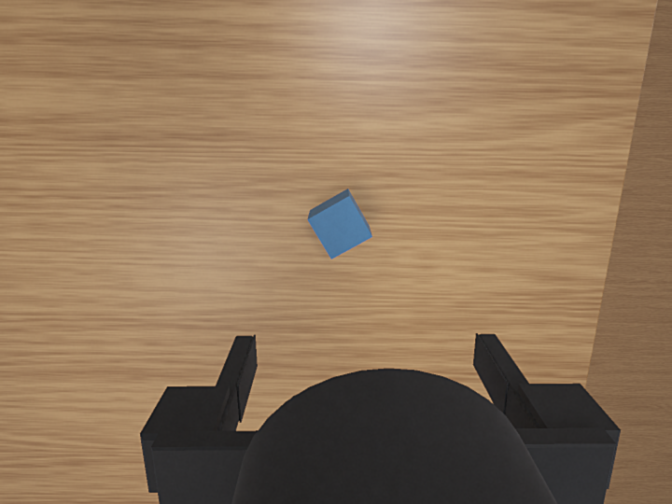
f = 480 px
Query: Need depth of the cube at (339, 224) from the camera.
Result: The distance from the camera to the cube at (339, 224) is 17.2 inches.
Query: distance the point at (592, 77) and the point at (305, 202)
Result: The direct distance between the point at (592, 77) and the point at (305, 202) works out to 11.4 inches.
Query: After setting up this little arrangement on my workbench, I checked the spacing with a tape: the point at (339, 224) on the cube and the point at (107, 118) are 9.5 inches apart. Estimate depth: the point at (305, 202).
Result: In camera coordinates, the point at (305, 202) has a depth of 18.8 inches.
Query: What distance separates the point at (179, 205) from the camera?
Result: Relative to the camera, the point at (179, 205) sits at a depth of 18.8 inches.
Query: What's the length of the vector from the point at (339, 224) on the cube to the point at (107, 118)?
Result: Measured point to point, the point at (339, 224) on the cube and the point at (107, 118) are 9.5 inches apart.
